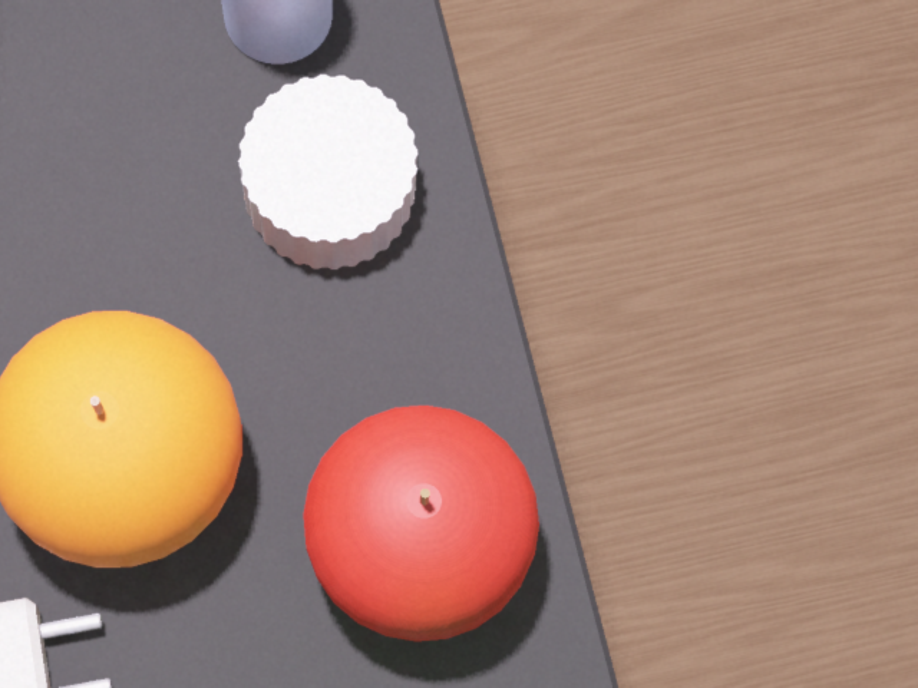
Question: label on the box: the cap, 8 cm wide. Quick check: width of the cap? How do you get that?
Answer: Actual size = 8.0 cm (given)
So the width is 8.0 cm.
